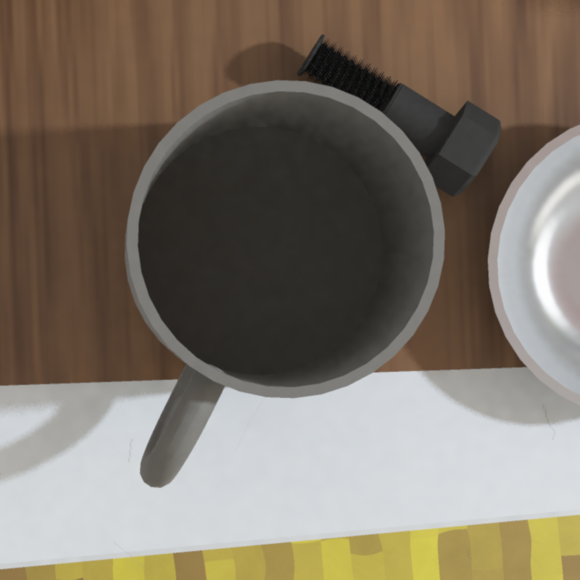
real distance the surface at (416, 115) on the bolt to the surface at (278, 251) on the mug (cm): 6
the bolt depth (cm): 59
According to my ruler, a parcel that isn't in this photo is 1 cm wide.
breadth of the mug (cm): 9
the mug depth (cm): 61
